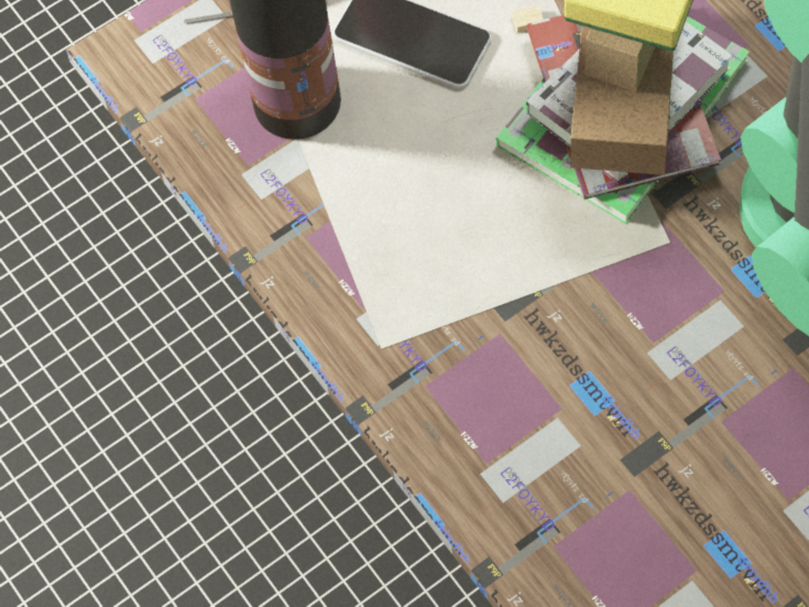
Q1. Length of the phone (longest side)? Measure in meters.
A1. around 0.15 metres

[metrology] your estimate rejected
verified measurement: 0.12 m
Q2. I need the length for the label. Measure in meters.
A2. 0.12 metres

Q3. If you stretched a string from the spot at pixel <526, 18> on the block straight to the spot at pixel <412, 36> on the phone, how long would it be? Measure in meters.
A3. around 0.09 metres

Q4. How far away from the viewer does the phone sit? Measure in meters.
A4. around 1.89 metres

